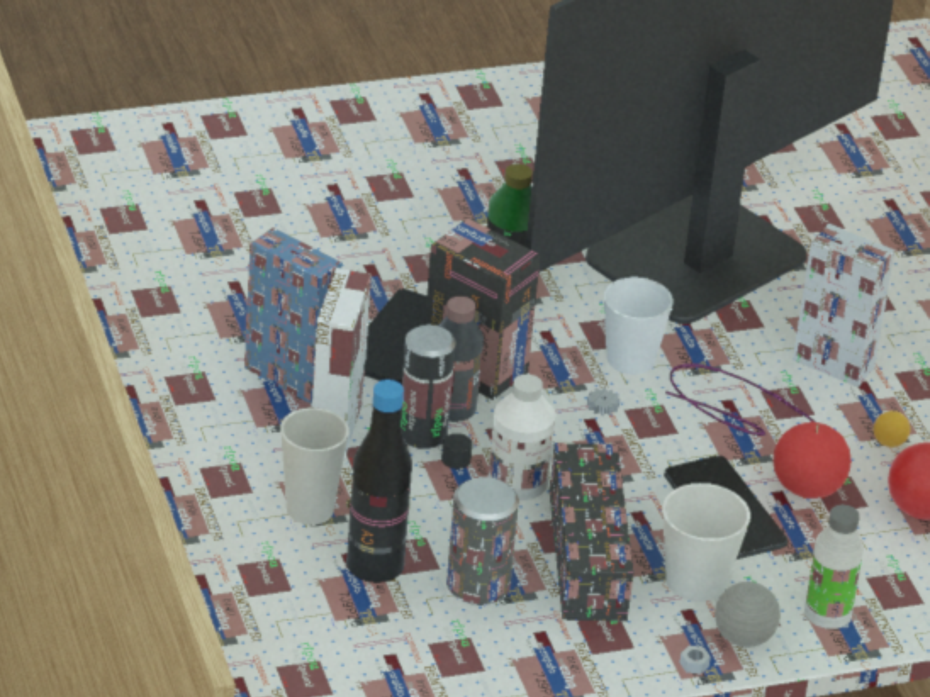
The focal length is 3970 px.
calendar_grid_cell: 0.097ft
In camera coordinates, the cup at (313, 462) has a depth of 13.4ft.
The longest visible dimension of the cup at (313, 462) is 0.4ft.
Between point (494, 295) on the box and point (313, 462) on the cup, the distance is 1ft.
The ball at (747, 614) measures 0.2ft across.
